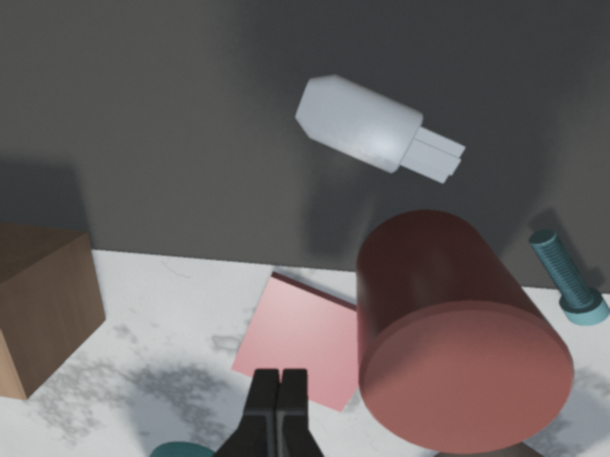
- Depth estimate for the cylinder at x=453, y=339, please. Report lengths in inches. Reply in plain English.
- Looks like 2.9 inches.
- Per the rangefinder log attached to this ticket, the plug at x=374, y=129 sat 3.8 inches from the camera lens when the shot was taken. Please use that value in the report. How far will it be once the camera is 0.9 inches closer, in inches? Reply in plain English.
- That comes to 2.9 inches.
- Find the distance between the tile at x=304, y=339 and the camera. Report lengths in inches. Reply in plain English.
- 5.5 inches.
